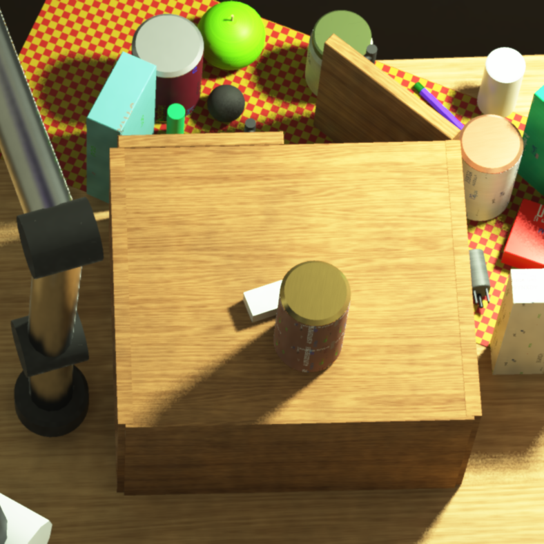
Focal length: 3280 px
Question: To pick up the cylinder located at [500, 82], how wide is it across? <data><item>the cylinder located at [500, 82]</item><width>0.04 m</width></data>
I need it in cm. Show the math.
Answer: True size: about 4.0 cm (your figure)
There's nothing to calculate: the width is 4.0 cm.
